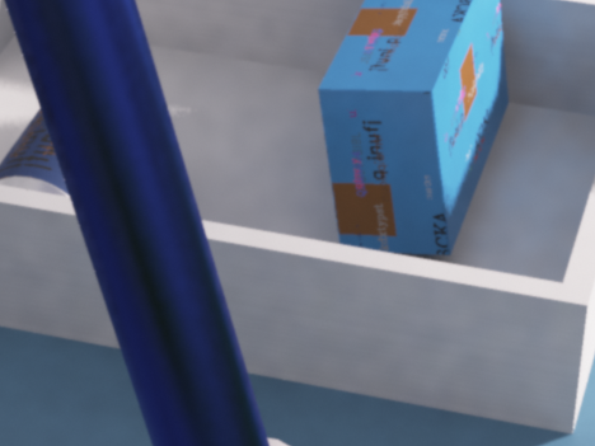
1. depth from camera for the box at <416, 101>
roughly 111.8 centimetres
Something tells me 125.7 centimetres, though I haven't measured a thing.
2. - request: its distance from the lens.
roughly 111.8 centimetres
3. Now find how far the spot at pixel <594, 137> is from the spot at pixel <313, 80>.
roughly 16.9 centimetres
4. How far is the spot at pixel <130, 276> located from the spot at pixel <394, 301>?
roughly 31.9 centimetres
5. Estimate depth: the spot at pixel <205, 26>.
roughly 133.8 centimetres
